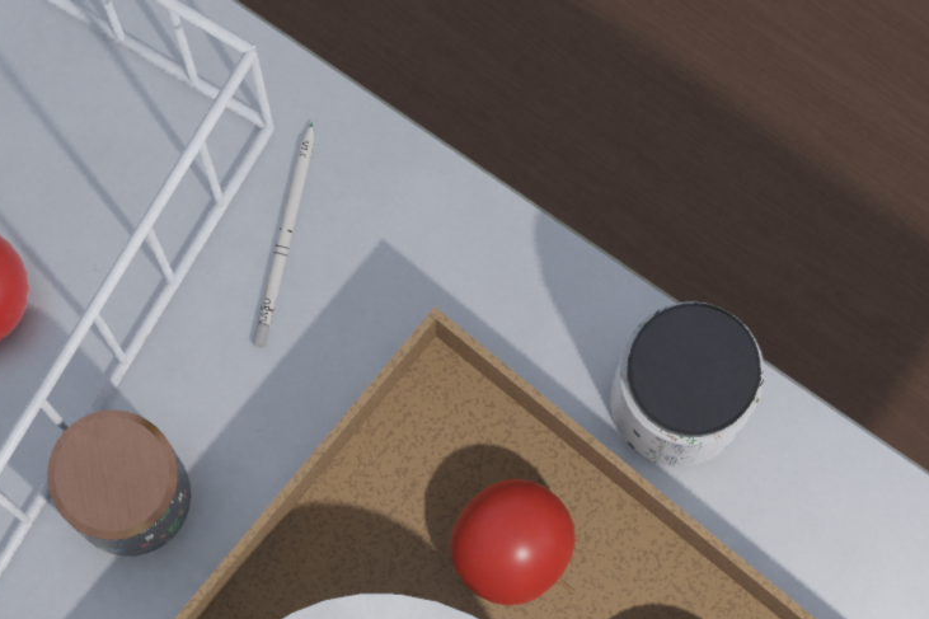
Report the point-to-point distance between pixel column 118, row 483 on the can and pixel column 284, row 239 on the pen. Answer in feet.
0.7 ft
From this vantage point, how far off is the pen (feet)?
7.2 ft
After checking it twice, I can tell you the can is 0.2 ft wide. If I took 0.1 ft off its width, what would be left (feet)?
0.1 ft
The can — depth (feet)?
6.4 ft
